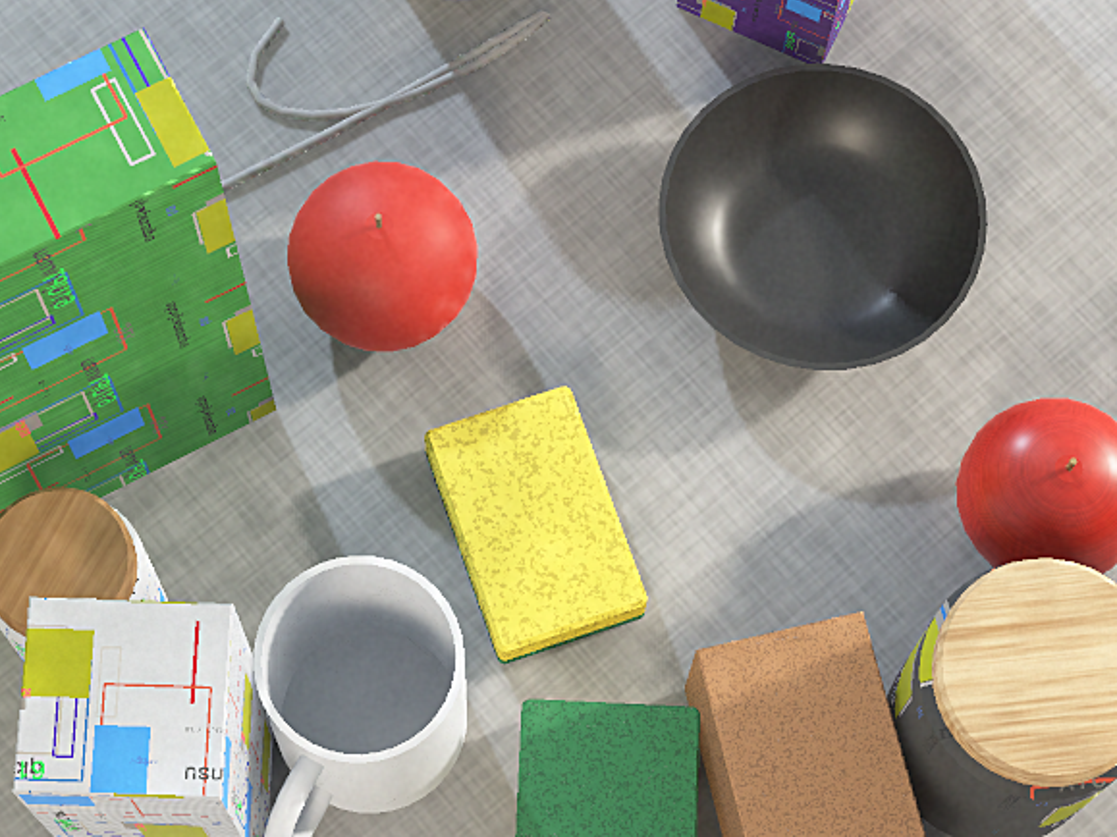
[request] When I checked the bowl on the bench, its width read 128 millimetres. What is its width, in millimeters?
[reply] 128 millimetres
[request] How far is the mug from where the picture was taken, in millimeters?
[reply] 1104 millimetres
